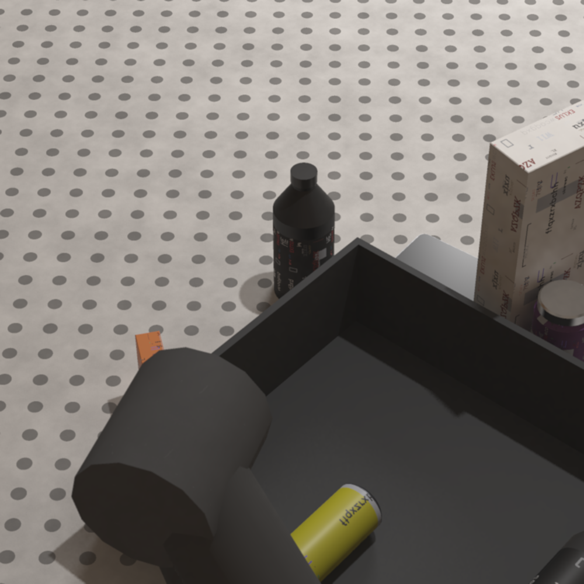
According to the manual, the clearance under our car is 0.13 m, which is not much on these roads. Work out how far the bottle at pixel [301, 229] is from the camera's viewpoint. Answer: 1.7 m
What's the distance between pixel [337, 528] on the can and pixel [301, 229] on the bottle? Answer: 0.4 m
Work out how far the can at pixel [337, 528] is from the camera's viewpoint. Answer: 1.5 m
